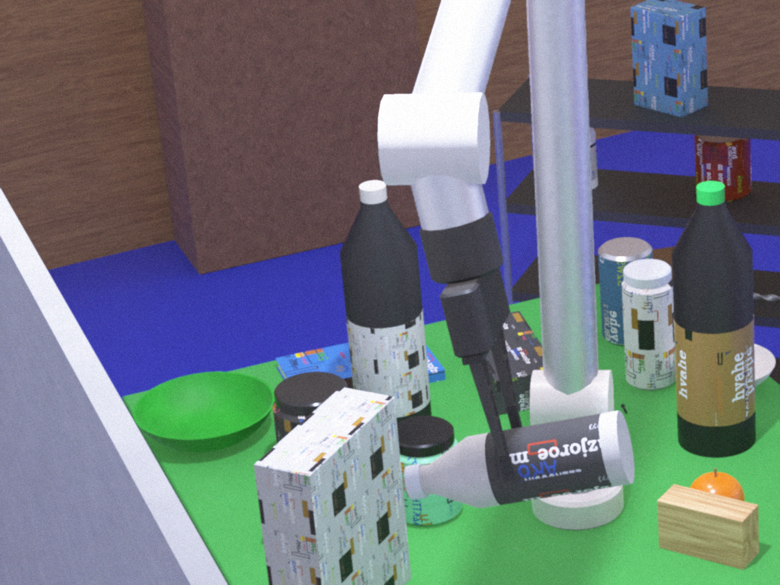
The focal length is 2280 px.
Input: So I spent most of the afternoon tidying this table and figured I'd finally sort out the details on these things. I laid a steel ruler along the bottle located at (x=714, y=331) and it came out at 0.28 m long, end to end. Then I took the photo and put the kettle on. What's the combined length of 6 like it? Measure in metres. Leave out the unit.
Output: 1.68
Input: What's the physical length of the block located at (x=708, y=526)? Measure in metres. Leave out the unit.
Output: 0.09
